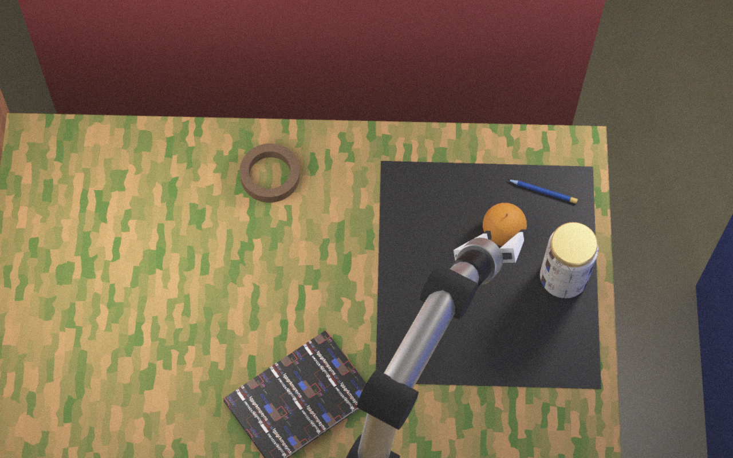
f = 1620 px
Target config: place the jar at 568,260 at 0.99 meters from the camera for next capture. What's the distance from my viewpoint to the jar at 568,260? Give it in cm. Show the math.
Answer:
True size ~ 8.4 cm
Edges: (545, 253), (593, 266)
Apparent size = sqrt((593 - 545)**2 + (266 - 253)**2) = 50 px
Depth = focal length * true size / apparent size = 1620 * 8.4 / 50 = 272.2 cm
